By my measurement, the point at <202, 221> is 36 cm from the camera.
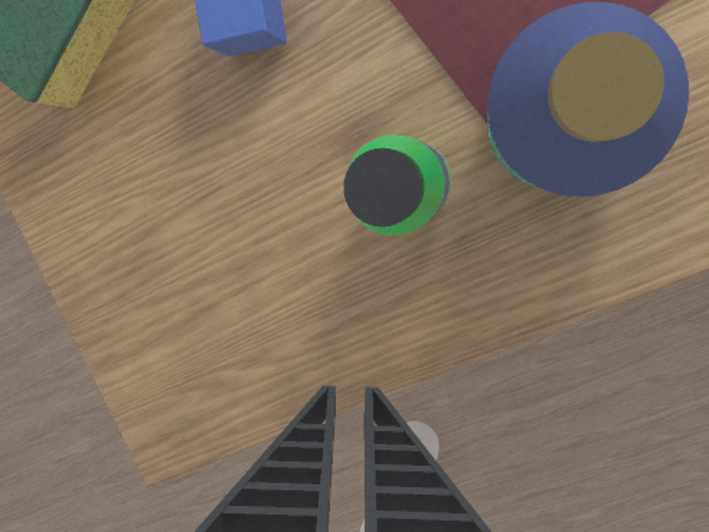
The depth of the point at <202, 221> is 36 cm.
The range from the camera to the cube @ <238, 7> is 30 cm.
